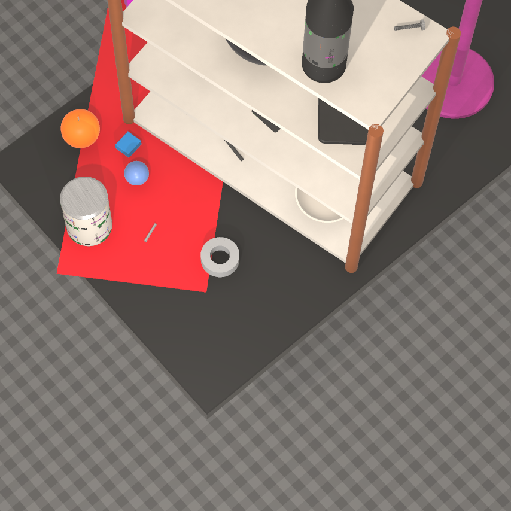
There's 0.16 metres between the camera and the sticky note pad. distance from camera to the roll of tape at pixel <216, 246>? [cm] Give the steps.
Actual span ≈ 6.1 cm
Opposite edges: (200, 256), (239, 256)
Span in the image = 239 − 200 = 39 px
Focal length ≈ 1570 px
Distance = focal length × actual span ÷ span in the image = 1570 × 6.1 ÷ 39 = 245.6 cm
